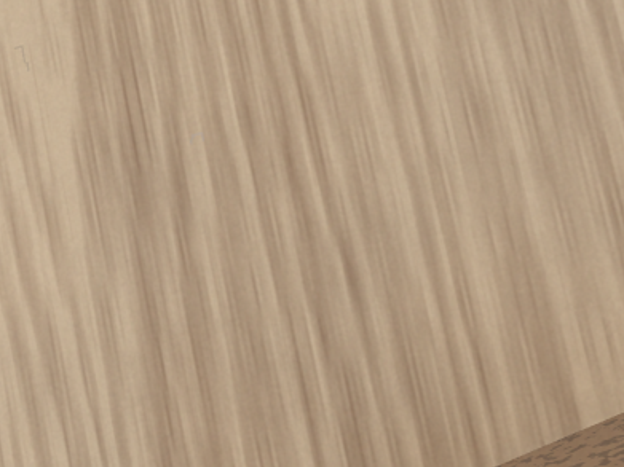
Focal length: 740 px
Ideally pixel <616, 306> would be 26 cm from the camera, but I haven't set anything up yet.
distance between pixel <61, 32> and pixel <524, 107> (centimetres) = 12.3
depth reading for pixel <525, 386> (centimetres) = 18.4
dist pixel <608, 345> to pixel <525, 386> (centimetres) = 2.1
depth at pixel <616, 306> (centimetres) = 18.5
